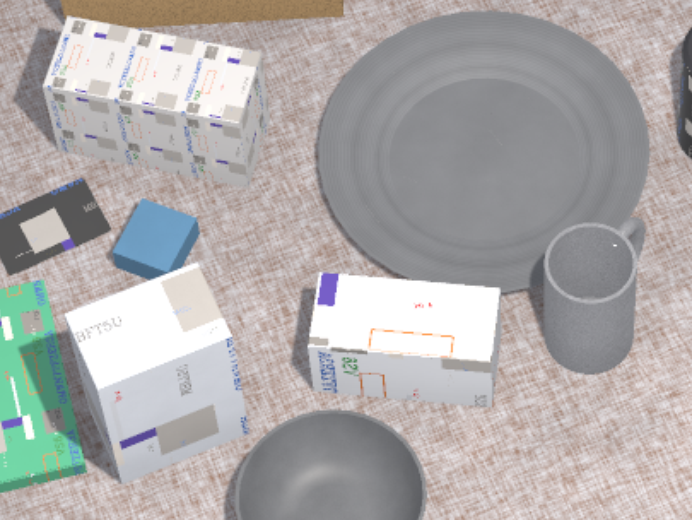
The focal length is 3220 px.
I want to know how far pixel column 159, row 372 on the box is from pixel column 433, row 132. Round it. 0.4 m
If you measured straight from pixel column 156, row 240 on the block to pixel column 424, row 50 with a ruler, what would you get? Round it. 0.3 m
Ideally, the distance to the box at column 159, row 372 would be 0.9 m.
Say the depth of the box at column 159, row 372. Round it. 2.3 m
